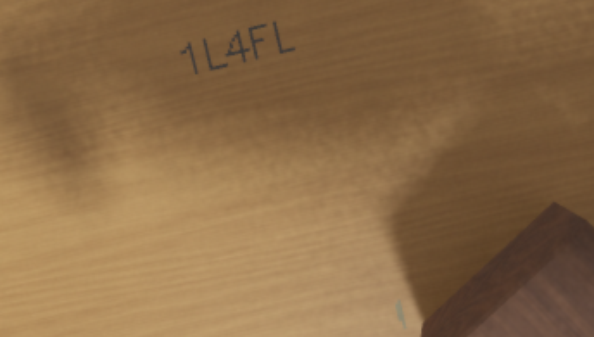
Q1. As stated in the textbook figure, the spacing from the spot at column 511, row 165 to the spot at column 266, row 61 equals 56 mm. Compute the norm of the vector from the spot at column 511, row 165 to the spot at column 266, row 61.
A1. 56 mm

